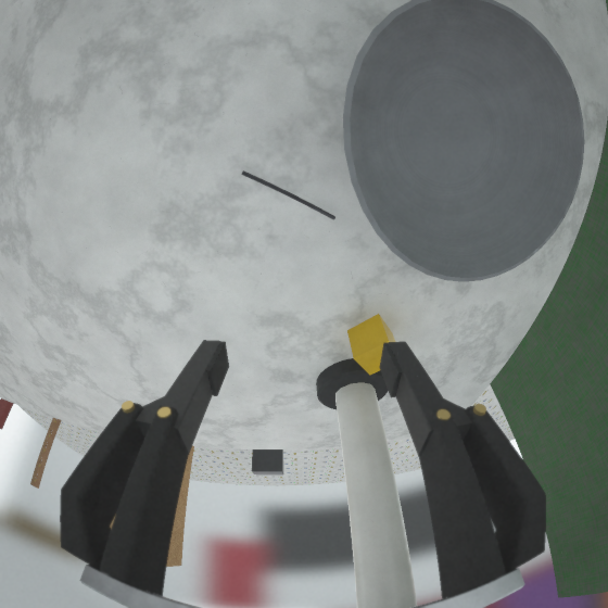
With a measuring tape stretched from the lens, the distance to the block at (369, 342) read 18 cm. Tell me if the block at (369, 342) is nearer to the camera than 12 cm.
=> No.
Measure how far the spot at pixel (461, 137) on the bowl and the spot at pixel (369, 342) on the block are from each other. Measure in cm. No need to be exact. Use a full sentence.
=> The spot at pixel (461, 137) on the bowl and the spot at pixel (369, 342) on the block are 14 cm apart.
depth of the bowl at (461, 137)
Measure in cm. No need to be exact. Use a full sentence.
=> The range from the camera to the bowl at (461, 137) is 11 cm.
